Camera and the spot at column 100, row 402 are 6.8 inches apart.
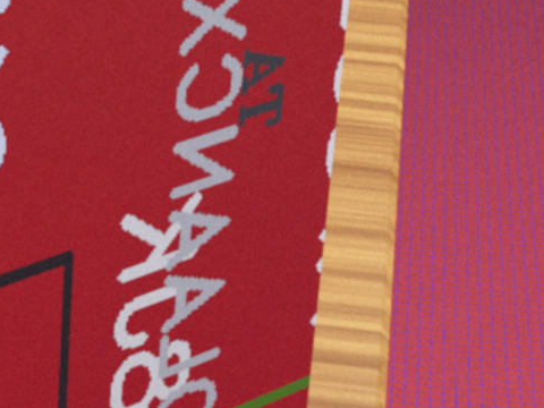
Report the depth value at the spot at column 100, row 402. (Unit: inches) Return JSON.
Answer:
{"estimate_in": 6.8}
